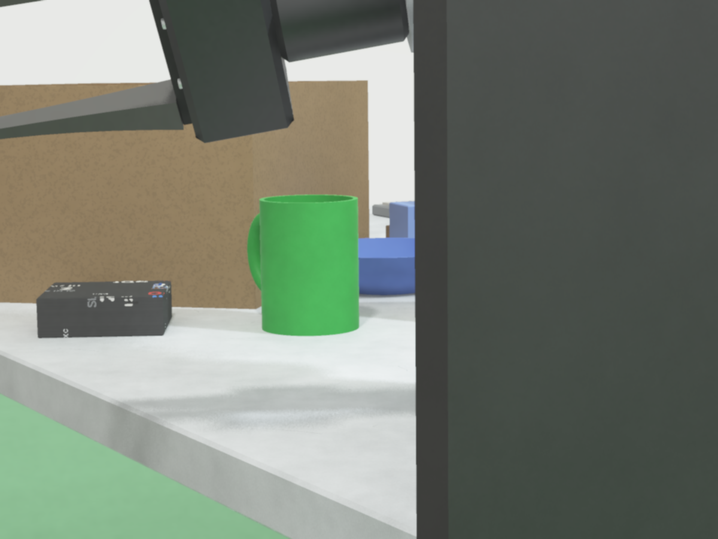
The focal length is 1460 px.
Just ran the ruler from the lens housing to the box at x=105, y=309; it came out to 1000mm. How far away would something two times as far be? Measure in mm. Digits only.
2000
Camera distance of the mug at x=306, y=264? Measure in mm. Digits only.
991
